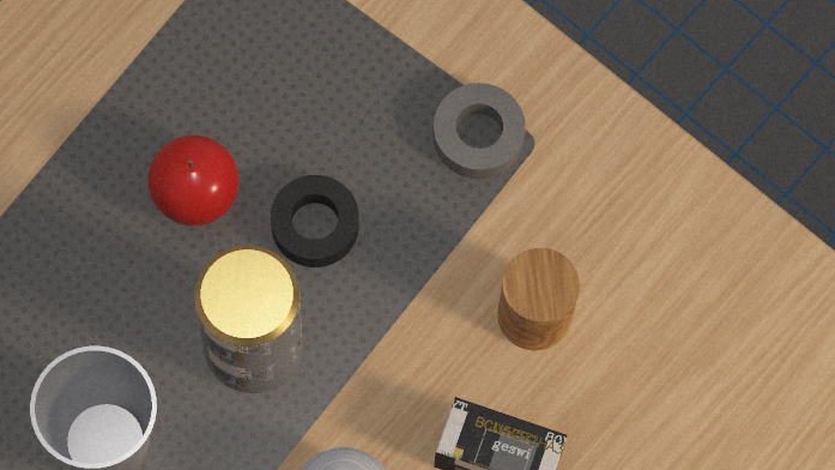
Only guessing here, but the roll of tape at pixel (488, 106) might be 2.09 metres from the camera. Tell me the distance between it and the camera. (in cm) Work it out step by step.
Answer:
Physical size ≈ 6.1 cm
Endpoints: (434, 130), (524, 130)
Size in the image = 524 - 434 = 90 px
Focal length ≈ 2860 px
Depth = focal length * physical size / size in the image = 2860 * 6.1 / 90 = 193.8 cm
